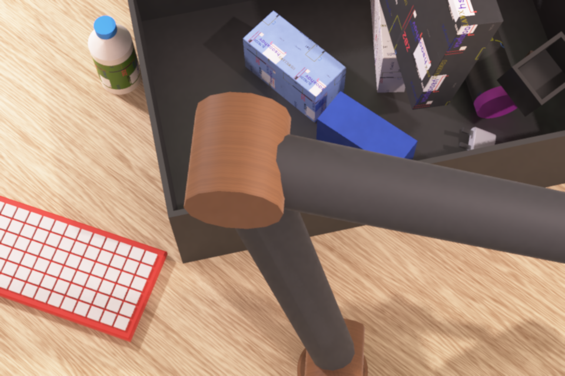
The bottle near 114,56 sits 1.36 metres from the camera.
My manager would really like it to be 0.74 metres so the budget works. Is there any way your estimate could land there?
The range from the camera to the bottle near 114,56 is 1.36 metres.
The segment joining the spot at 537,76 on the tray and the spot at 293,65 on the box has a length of 0.33 metres.
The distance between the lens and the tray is 1.34 metres.
